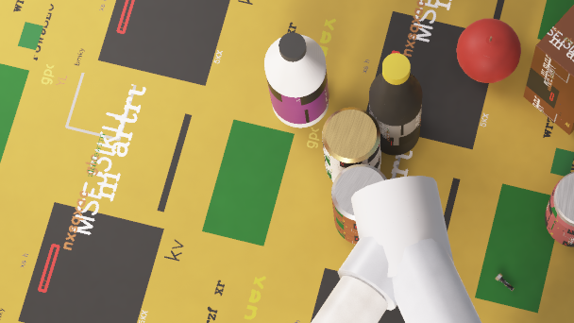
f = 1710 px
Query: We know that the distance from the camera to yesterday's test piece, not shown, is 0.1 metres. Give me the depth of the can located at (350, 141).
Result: I'd say 1.93 metres.
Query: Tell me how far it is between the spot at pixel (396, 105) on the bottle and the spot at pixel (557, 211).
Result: I'd say 0.22 metres.
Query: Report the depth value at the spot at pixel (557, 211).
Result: Somewhere near 1.92 metres.
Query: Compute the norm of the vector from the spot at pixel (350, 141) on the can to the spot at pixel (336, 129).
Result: Somewhere around 0.02 metres.
